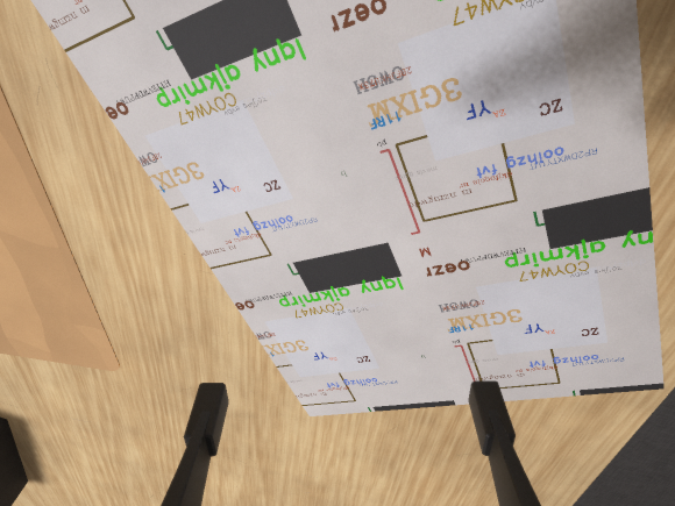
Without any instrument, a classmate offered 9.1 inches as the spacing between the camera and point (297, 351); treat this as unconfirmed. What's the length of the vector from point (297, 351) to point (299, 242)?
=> 3.3 inches.
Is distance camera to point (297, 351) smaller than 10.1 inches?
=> Nope.
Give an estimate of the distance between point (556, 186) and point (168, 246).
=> 7.6 inches.
